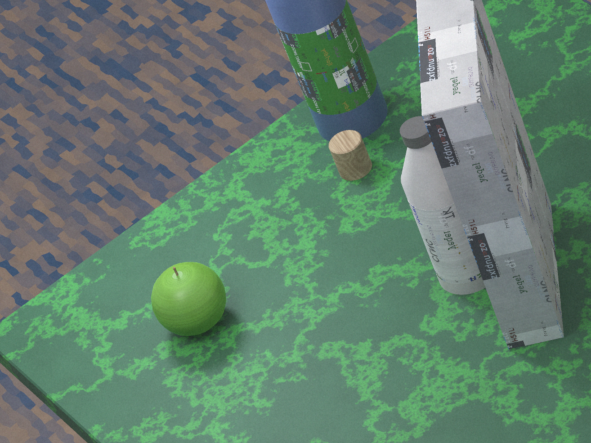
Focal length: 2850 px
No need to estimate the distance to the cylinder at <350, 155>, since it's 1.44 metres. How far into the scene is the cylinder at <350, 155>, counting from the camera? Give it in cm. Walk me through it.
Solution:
Distance from the camera ≈ 144.0 cm, as given
There's nothing to calculate: the depth is 144.0 cm.
